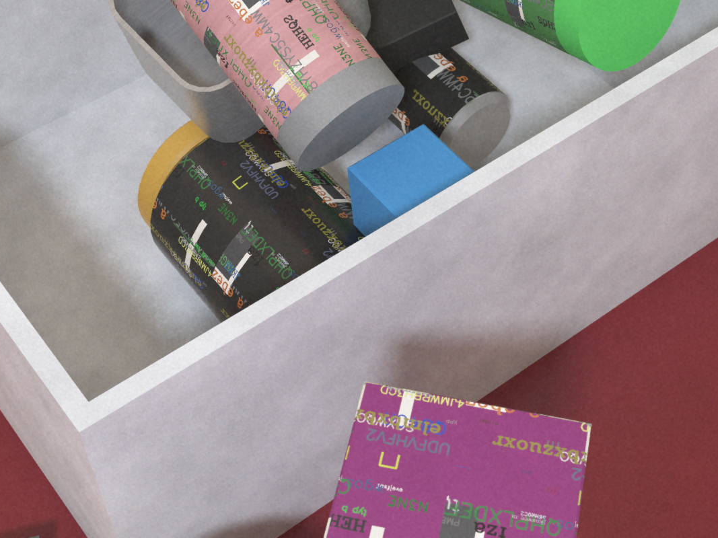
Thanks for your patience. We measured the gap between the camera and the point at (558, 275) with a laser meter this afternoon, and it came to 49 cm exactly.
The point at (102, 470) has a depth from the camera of 38 cm.
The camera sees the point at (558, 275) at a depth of 49 cm.
